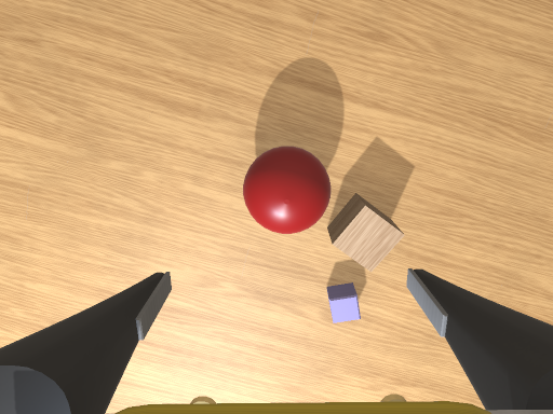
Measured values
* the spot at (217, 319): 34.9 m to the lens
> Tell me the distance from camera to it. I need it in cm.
It looks closer to 34.9 cm, so I'd double-check that 34.9 m.
